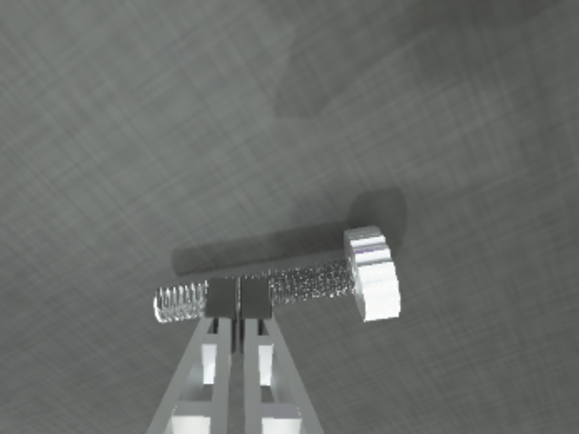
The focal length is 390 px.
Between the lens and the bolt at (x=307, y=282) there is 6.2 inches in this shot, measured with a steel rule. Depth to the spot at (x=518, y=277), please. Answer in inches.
Depth: 7.8 inches.

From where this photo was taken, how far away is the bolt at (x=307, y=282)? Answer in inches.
From what you told me, 6.2 inches.

